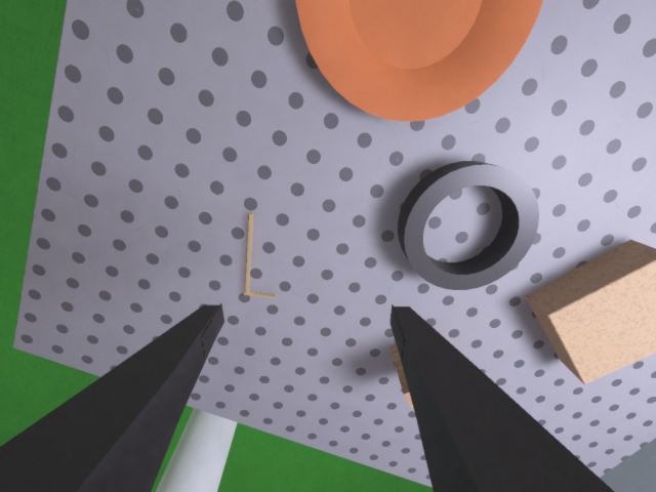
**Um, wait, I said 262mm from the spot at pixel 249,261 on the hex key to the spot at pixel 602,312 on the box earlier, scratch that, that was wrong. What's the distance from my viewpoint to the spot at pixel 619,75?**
214mm

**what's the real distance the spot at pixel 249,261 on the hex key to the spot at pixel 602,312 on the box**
312mm

